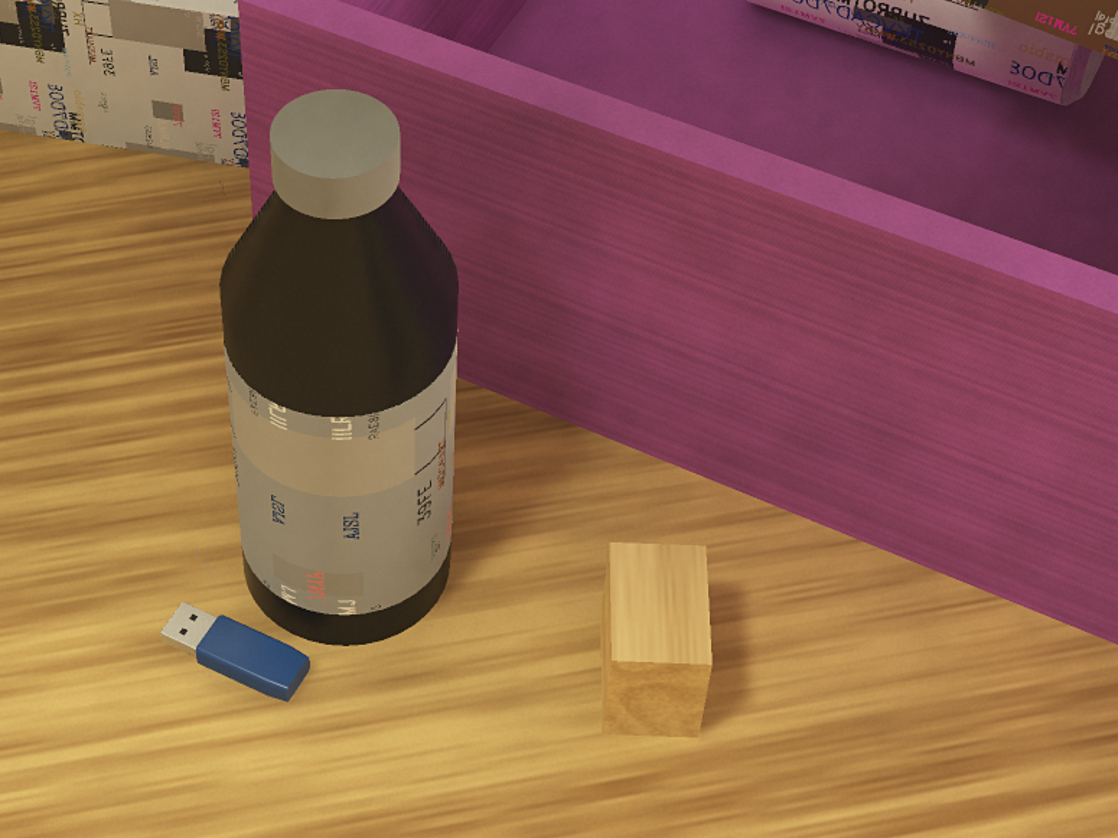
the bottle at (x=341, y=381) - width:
2.2 inches
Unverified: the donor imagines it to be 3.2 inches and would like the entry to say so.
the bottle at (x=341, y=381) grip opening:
2.2 inches
